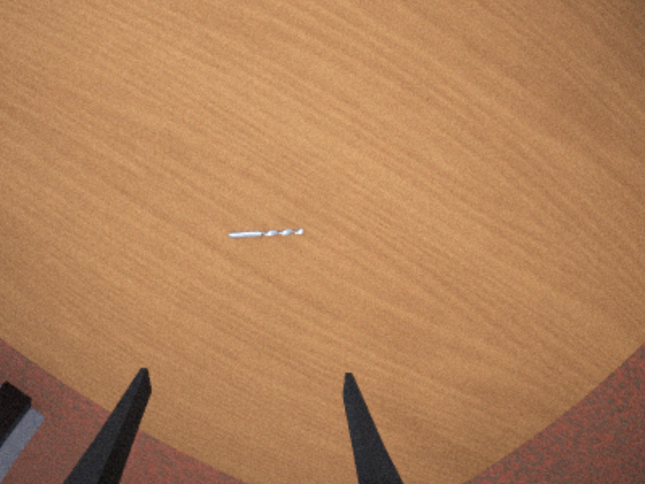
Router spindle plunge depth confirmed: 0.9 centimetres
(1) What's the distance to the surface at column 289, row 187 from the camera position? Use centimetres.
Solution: 37.1 centimetres
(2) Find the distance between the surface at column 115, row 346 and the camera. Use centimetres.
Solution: 49.4 centimetres
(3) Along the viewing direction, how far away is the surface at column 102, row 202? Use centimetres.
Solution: 39.8 centimetres
